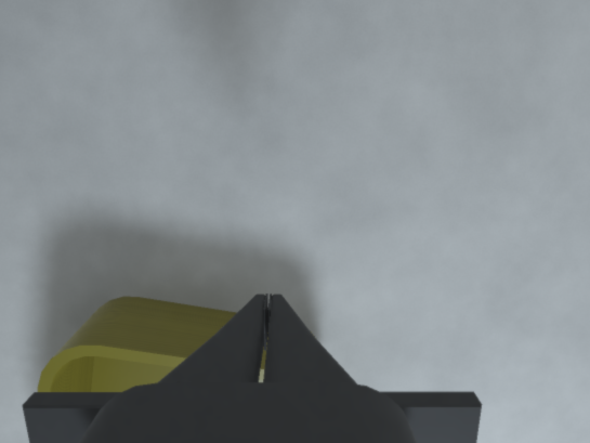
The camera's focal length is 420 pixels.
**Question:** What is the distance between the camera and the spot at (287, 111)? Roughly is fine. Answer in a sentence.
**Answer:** Relative to the camera, the spot at (287, 111) sits at a depth of 25 cm.

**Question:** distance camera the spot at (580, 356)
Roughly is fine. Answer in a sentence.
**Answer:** The camera sees the spot at (580, 356) at a depth of 30 cm.

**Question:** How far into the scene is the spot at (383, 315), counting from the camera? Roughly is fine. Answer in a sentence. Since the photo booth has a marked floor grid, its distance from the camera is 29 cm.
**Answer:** The spot at (383, 315) sits 29 cm from the camera.

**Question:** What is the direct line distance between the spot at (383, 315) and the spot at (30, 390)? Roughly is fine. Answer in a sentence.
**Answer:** Measured point to point, the spot at (383, 315) and the spot at (30, 390) are 25 cm apart.

